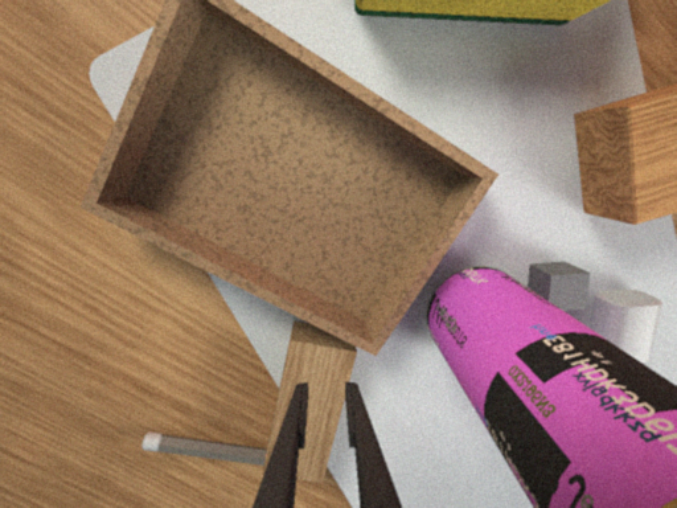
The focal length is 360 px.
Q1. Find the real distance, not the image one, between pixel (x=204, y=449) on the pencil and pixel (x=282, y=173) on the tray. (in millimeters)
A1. 162

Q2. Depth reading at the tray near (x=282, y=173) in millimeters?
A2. 171

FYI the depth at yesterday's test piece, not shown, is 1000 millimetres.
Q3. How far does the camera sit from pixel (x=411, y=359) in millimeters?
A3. 206

